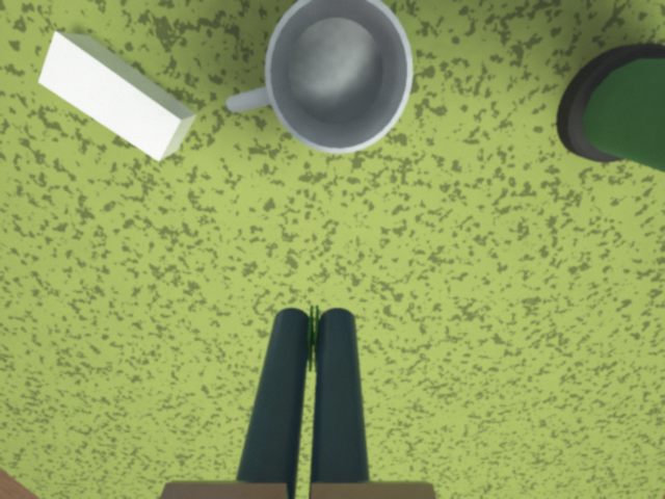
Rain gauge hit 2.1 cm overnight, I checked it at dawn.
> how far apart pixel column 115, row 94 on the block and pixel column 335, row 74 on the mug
about 16.6 cm
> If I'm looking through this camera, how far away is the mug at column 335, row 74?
about 27.3 cm
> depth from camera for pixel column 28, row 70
about 27.3 cm
